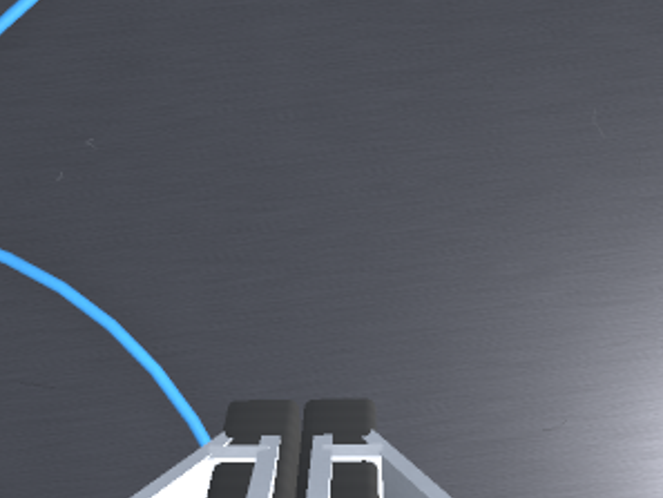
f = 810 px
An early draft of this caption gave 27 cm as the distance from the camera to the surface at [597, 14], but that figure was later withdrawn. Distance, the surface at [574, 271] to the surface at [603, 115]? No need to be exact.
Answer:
Going straight from the surface at [574, 271] to the surface at [603, 115] covers 4 cm.
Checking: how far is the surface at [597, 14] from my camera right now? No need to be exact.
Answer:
The surface at [597, 14] has a depth from the camera of 22 cm.
